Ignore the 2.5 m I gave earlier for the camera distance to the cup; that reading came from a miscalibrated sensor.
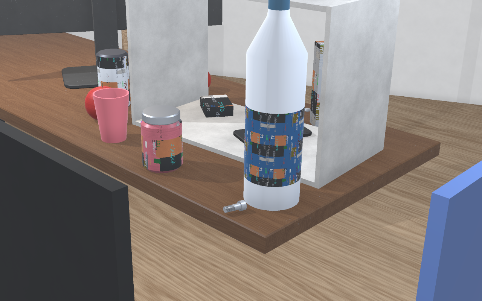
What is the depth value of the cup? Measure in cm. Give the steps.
Physical size: about 10.7 cm
Opposite edges: (110, 88), (110, 143)
Size in the image = 143 - 88 = 55 px
Focal length: about 630 px
Distance = focal length * physical size / size in the image = 630 * 10.7 / 55 = 122.6 cm
